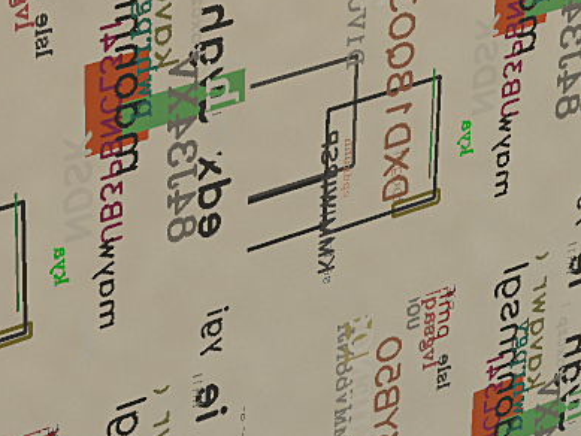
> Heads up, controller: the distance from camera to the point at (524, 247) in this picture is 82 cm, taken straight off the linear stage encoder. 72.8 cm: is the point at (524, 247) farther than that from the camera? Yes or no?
yes
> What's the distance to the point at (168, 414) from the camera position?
That's 75.8 cm.
